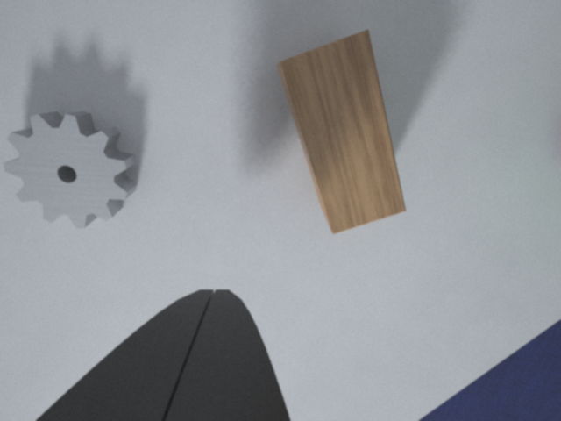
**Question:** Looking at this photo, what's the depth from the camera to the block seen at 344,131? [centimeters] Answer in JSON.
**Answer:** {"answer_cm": 10.8}

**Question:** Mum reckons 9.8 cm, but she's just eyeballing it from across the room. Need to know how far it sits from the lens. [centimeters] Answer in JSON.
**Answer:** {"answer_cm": 10.8}

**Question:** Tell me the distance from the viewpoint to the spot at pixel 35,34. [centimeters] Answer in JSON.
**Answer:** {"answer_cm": 12}

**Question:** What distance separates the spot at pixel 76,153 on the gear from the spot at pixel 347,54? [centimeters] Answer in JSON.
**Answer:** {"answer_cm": 10.2}

